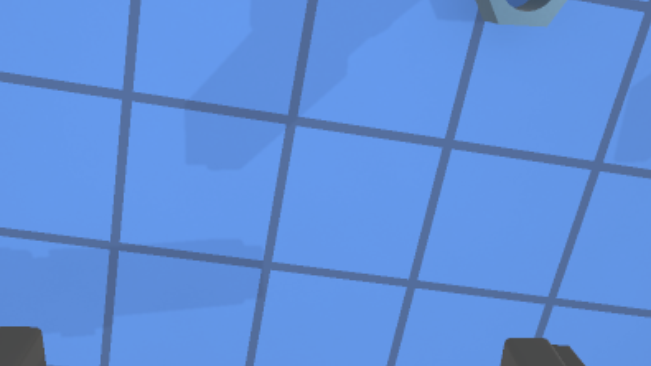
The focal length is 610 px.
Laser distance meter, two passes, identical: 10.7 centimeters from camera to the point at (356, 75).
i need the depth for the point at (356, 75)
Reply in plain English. The range from the camera to the point at (356, 75) is 10.7 centimeters.
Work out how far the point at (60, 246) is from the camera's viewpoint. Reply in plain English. The depth of the point at (60, 246) is 11.2 centimeters.
